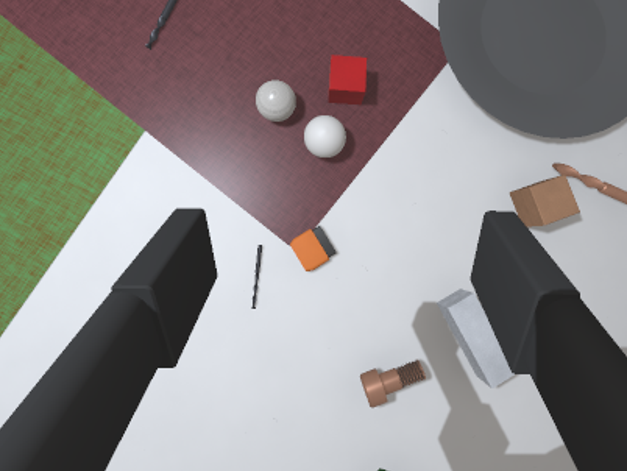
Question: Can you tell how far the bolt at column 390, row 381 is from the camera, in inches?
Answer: 14.1

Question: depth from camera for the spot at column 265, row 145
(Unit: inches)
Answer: 15.2

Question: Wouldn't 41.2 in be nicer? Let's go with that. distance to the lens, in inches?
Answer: 15.2

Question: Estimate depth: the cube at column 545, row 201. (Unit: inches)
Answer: 13.6

